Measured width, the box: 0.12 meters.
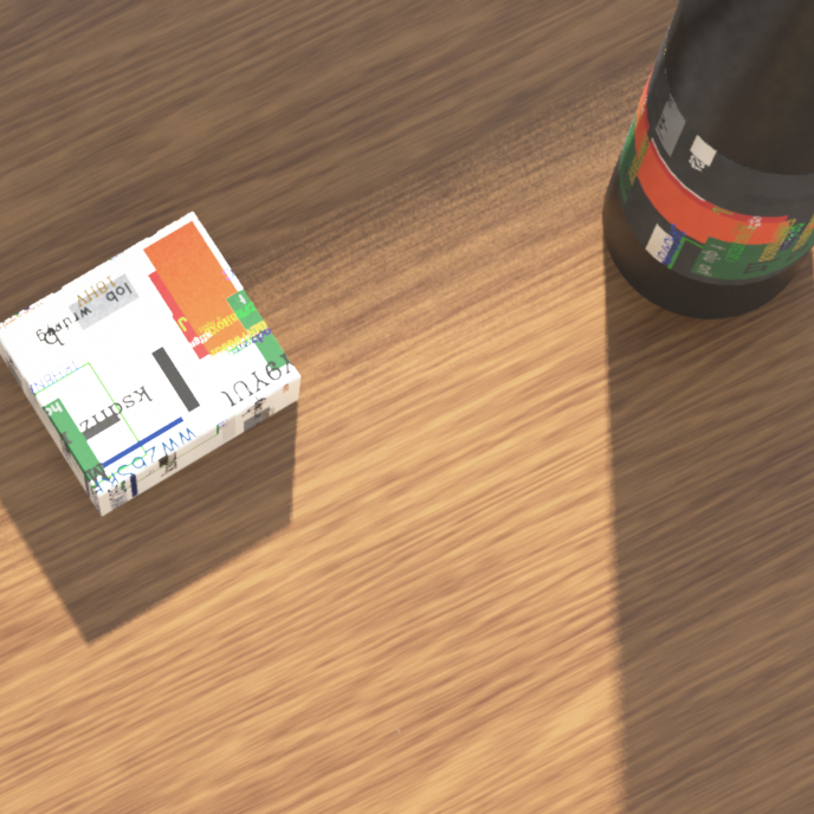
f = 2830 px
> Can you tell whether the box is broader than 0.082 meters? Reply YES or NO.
YES
